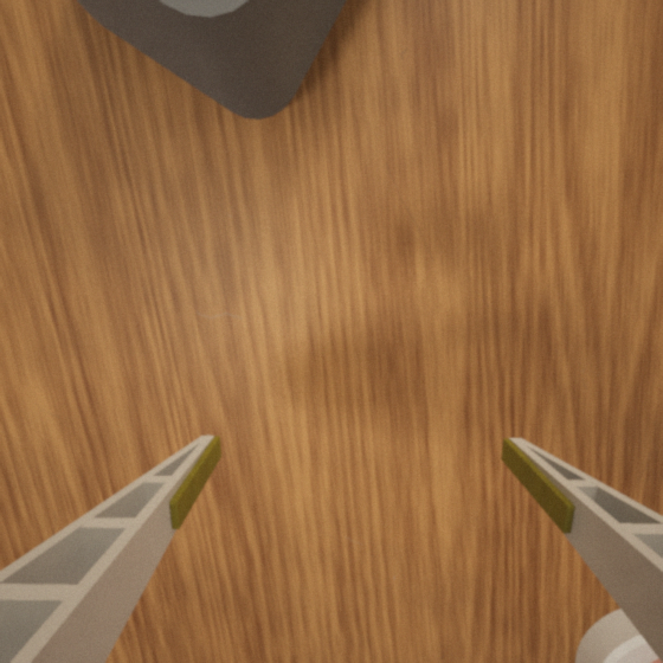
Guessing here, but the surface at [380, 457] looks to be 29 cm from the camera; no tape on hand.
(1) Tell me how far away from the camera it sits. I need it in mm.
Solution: Somewhere near 219 mm.
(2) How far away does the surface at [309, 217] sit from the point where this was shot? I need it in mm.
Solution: 193 mm from the camera.
